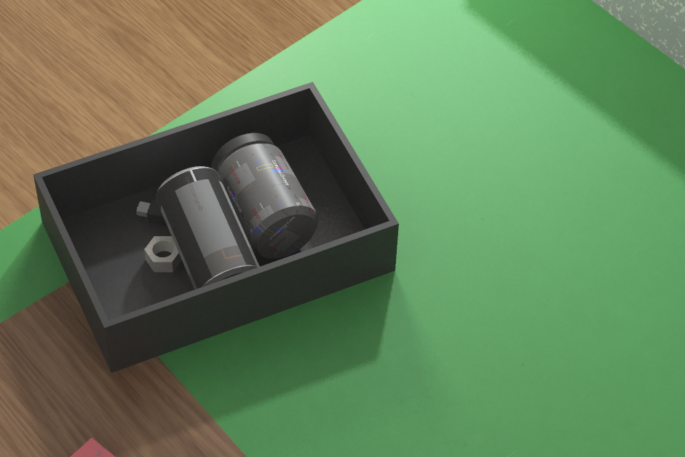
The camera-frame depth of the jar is 1.74 m.
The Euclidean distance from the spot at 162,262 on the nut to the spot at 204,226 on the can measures 0.07 m.
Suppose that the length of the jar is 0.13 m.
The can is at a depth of 1.76 m.
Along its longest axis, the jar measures 0.13 m.
